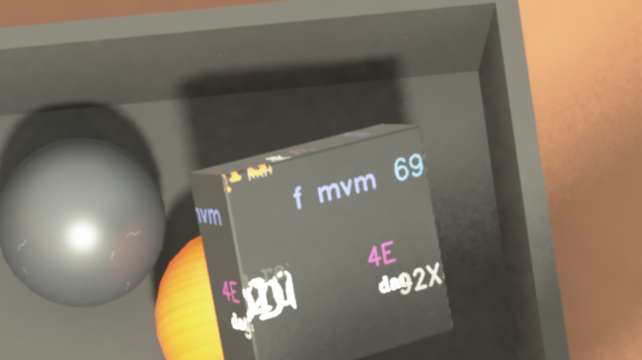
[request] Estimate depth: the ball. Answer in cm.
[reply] Around 78.3 centimeters.
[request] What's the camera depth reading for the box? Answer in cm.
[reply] Around 73.7 centimeters.
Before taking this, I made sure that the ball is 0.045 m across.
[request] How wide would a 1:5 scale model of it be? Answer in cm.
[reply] 0.9 centimeters.
